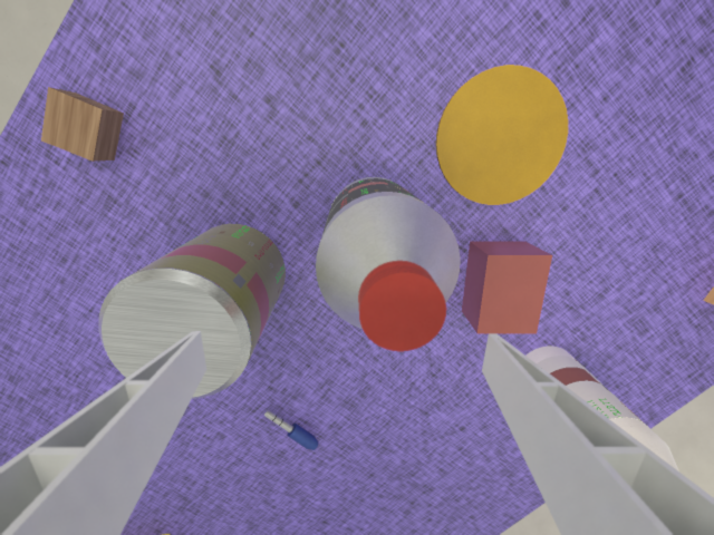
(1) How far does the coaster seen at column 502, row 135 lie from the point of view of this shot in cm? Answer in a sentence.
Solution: It's 24.1 cm away.
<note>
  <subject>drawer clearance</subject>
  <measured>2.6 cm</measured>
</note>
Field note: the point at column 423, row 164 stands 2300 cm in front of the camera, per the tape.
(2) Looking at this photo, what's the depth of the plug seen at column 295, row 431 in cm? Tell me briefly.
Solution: 31.2 cm, roughly.
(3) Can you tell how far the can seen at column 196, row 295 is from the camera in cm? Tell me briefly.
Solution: Approximately 16.1 cm.
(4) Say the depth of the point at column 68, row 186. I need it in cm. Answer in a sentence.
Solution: The depth is 24.9 cm.
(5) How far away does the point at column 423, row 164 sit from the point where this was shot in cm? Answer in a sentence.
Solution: Roughly 25 cm. The 2300 cm figure must have the wrong number or unit.
